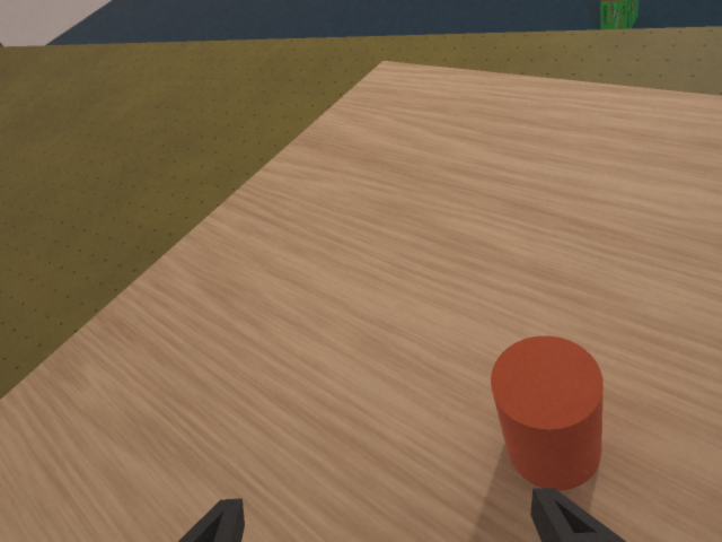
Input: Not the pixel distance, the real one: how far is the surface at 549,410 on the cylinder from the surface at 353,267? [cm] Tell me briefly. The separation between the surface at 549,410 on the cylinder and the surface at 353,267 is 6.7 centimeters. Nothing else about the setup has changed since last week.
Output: It comes to 6.7 cm.
